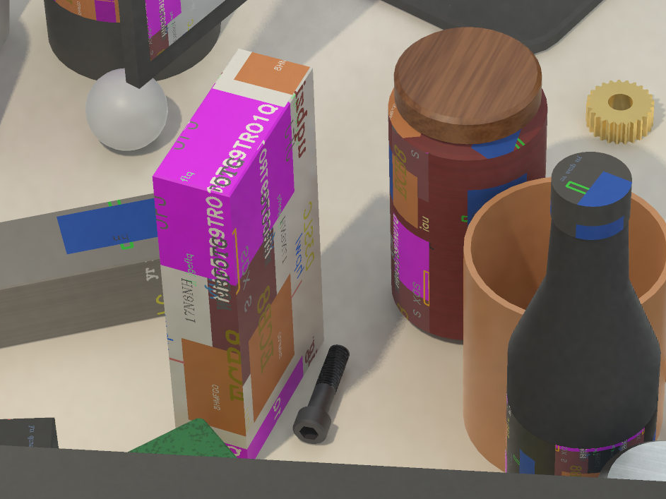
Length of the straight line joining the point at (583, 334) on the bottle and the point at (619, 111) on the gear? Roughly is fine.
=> Roughly 34cm.
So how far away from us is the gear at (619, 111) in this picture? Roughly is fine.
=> Roughly 150cm.
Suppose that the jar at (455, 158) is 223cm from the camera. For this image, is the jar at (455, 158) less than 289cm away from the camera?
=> Yes.
